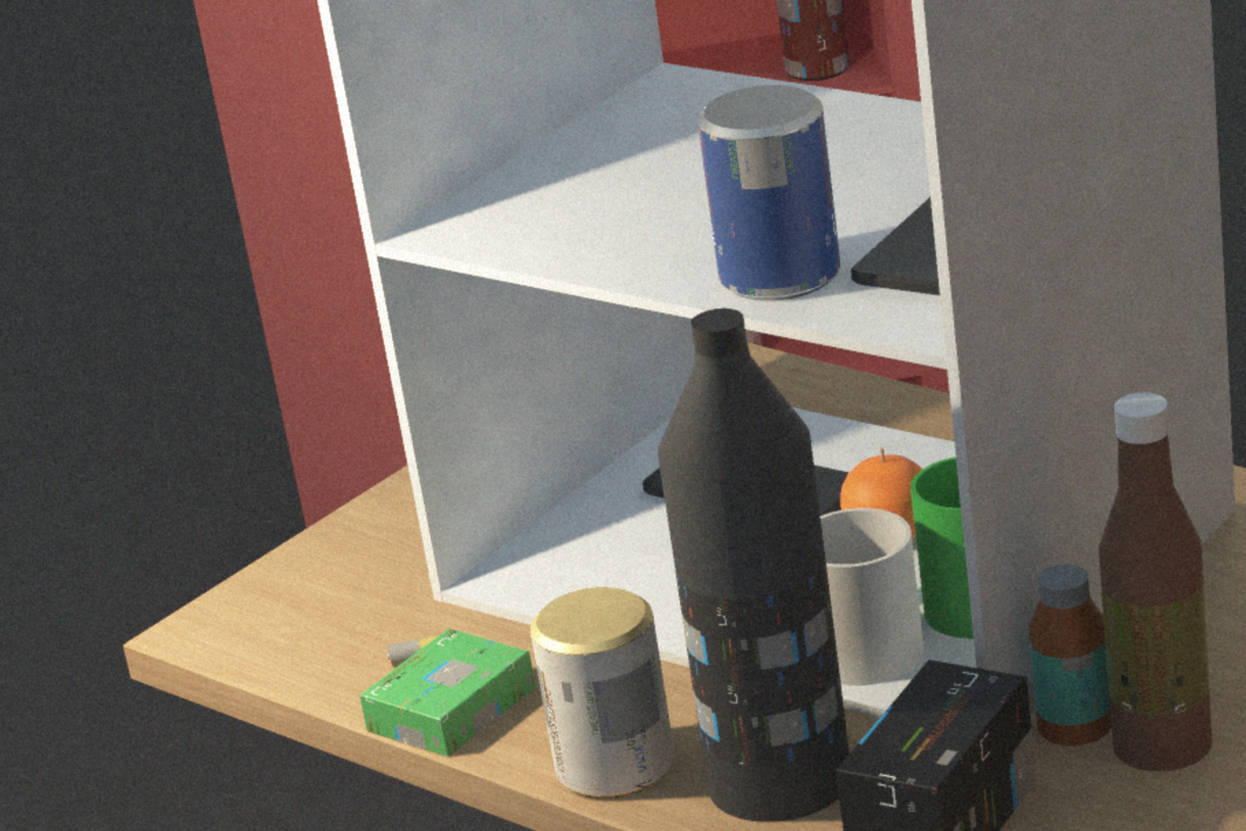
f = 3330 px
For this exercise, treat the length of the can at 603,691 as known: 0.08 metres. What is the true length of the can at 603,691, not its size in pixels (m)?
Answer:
0.08 metres
